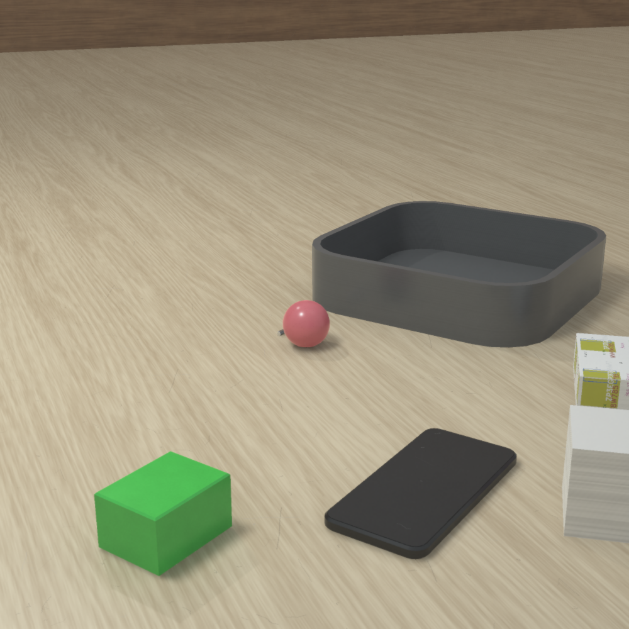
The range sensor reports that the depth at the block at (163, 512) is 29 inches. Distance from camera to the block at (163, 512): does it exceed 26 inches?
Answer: yes
